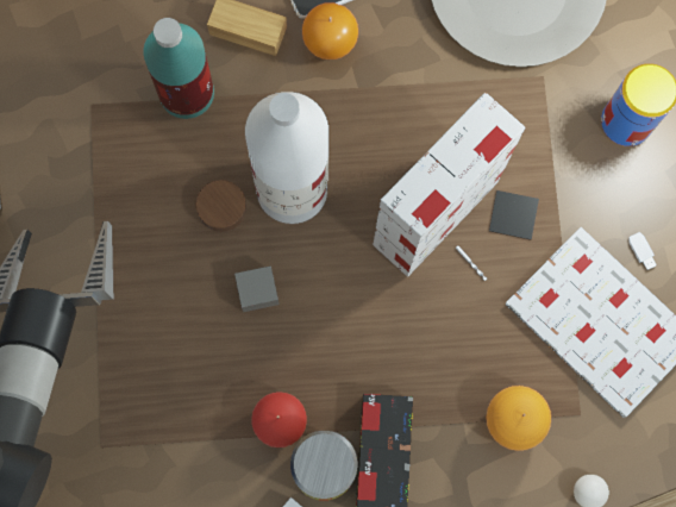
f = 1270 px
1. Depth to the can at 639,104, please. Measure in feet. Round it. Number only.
5
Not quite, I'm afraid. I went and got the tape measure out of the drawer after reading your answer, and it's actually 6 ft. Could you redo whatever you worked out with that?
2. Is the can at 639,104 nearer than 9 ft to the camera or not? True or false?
true
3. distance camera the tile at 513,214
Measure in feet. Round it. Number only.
6
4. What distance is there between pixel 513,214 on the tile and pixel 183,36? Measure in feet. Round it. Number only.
2
